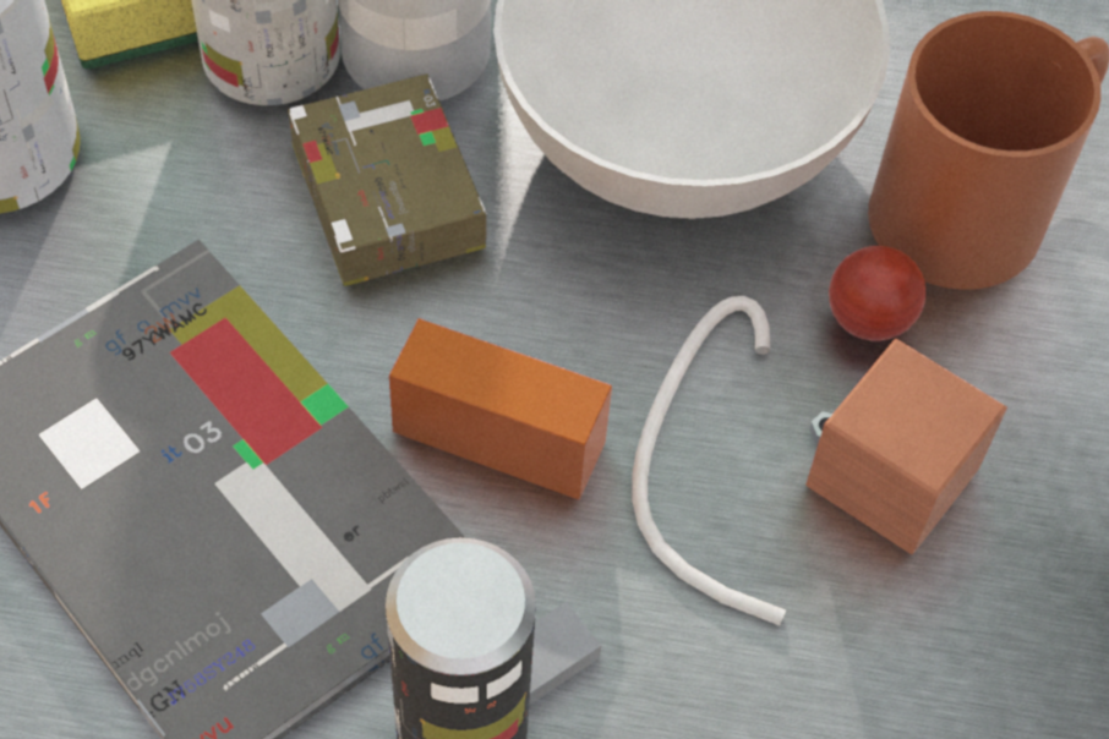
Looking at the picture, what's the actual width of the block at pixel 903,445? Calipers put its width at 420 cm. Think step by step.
420 cm can't be right, so I'll go by the picture.
Depth ≈ 80.6 cm
Opposite edges: (842, 404), (966, 485)
Size in pixels = √((966 − 842)² + (485 − 404)²) = 148 px
Focal length ≈ 1930 px
Real size = depth × size in pixels / focal length = 80.6 × 148 / 1930 = 6.2 cm
